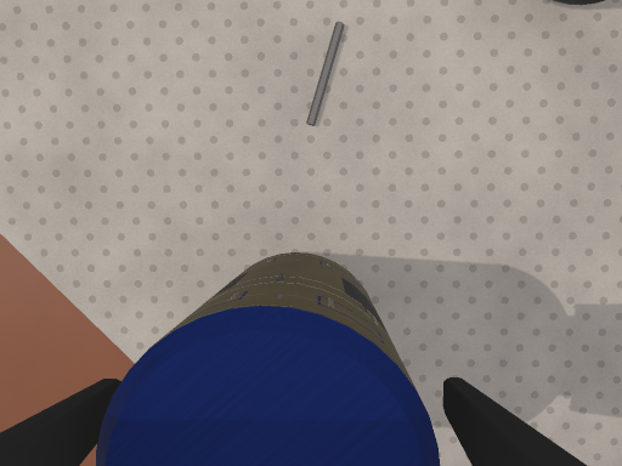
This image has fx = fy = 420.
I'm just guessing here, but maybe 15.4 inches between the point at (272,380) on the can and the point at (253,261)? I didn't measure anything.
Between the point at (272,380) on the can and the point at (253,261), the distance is 4.4 inches.
